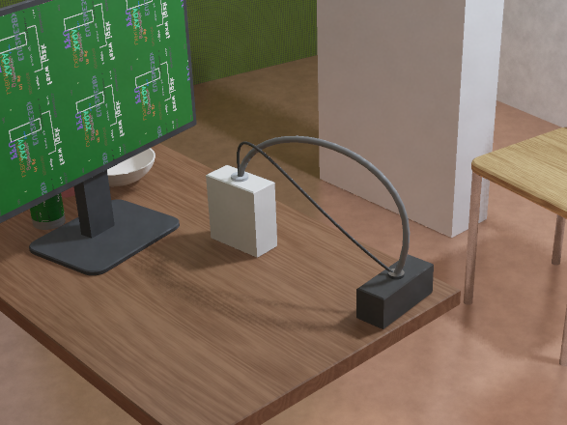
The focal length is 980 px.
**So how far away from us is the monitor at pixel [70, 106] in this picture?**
157 cm

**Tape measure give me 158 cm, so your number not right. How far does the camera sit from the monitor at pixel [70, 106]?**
158 cm

